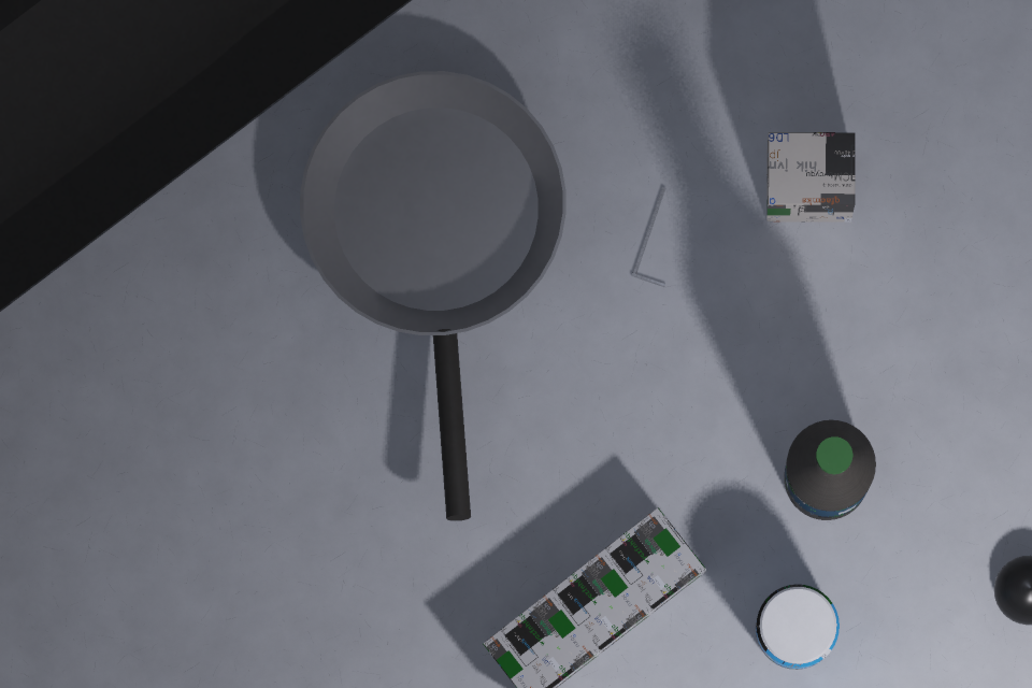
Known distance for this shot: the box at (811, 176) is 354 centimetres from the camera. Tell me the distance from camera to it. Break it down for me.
Distance from the camera: about 354.0 cm (your figure)
There's nothing to calculate: the depth is 354.0 cm.
